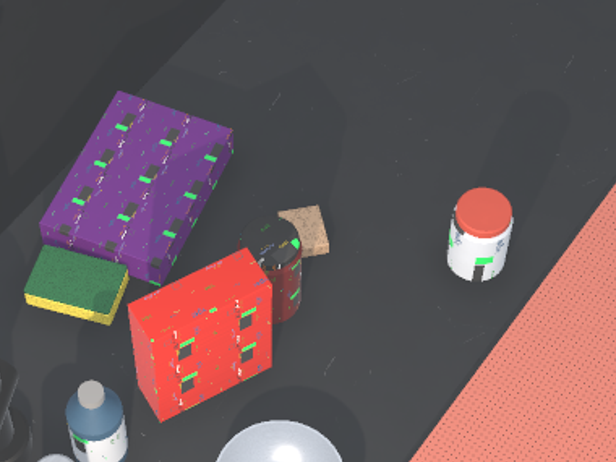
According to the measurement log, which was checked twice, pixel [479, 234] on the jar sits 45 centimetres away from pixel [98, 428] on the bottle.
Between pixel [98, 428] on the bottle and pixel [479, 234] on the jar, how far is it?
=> 45 centimetres.
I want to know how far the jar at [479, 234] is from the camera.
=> 182 centimetres.
